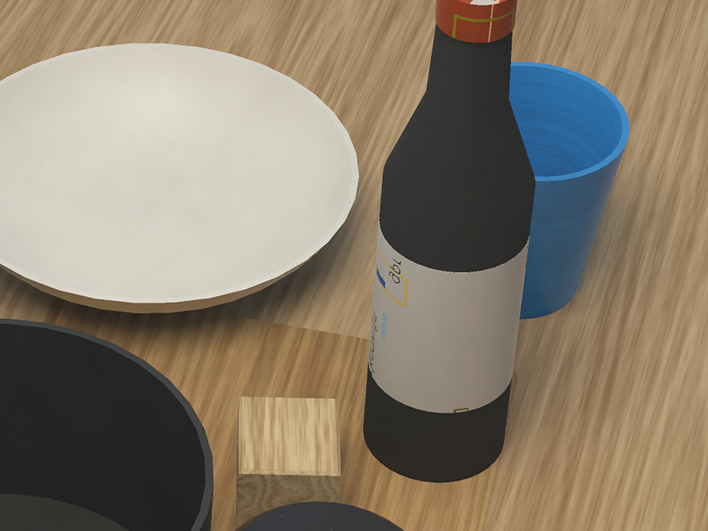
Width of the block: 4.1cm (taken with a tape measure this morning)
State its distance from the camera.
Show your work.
True span = 4.1 cm (as stated)
Opposite edges: (237, 462), (339, 462)
Apparent span = 339 − 237 = 102 px
Focal length ≈ 2750 px
Depth = focal length × true span ÷ apparent span = 2750 × 4.1 ÷ 102 = 110.5 cm
